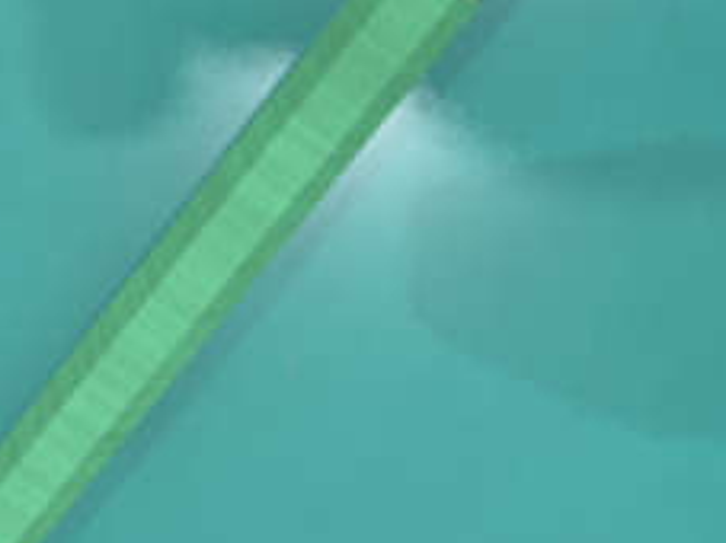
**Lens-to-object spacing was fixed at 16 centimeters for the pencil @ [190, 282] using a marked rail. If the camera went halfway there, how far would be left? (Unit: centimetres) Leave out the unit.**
8

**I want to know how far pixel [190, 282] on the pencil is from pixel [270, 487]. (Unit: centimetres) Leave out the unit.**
3.7

